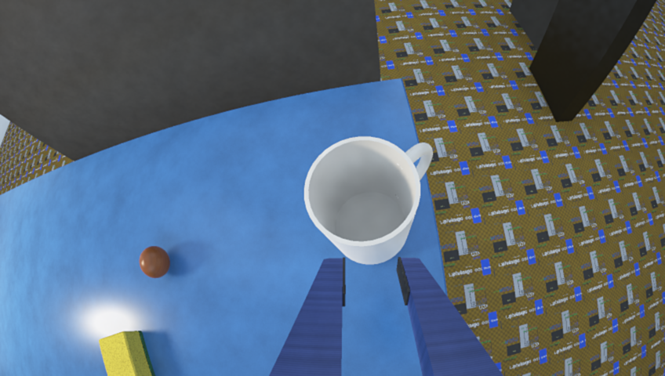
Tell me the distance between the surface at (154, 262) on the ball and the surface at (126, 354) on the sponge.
5 inches

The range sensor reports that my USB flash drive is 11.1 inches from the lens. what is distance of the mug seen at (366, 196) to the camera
12.1 inches

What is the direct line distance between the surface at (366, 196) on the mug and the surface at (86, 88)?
34.4 inches

